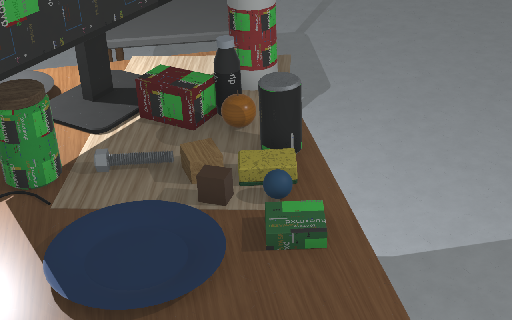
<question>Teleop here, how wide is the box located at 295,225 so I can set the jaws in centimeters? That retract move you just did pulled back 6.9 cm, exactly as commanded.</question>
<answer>about 7.8 cm</answer>
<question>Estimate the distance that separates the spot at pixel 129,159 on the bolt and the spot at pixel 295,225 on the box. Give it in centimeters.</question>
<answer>about 32.3 cm</answer>
